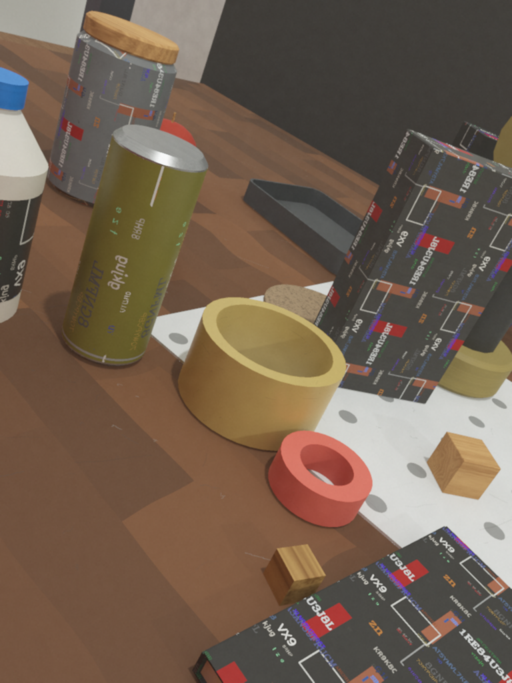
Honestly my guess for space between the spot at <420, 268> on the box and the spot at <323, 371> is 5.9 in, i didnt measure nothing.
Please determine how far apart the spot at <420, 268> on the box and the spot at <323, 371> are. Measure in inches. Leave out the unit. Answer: 3.8
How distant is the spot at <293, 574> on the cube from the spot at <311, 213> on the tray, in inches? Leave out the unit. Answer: 23.7
